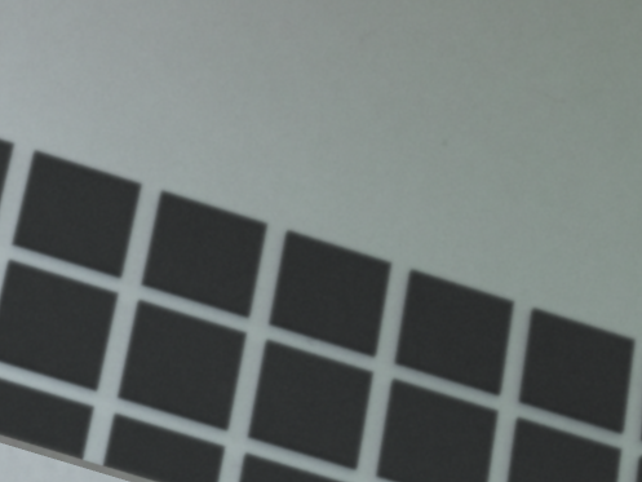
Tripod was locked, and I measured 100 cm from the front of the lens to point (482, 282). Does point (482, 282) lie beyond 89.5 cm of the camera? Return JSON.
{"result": true}
